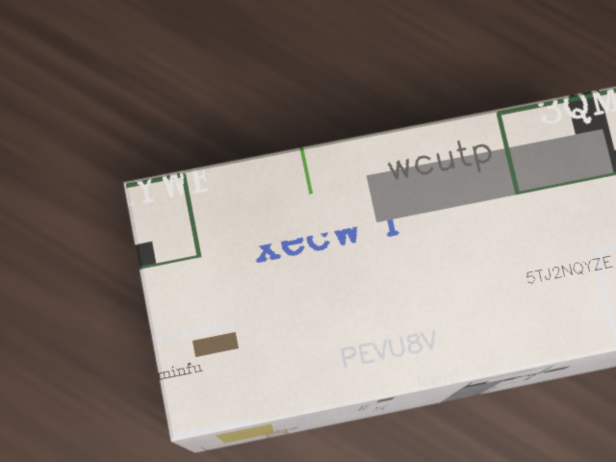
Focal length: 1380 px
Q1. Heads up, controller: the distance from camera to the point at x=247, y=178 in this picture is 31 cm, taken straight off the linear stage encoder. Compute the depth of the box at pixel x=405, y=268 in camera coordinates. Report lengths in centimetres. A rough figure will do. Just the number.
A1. 31

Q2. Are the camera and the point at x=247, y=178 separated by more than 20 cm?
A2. yep

